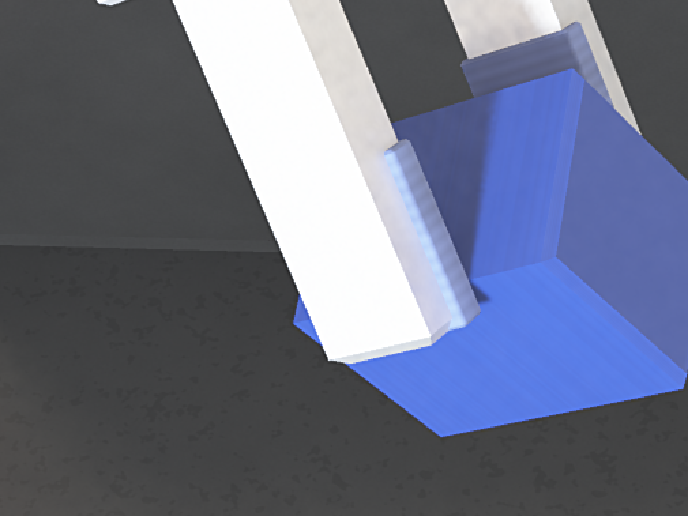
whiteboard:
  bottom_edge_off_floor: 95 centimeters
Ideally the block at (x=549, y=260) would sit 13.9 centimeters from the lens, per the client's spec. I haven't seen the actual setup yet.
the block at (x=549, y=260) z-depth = 33.6 centimeters.
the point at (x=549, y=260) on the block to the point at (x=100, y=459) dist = 44 centimeters.
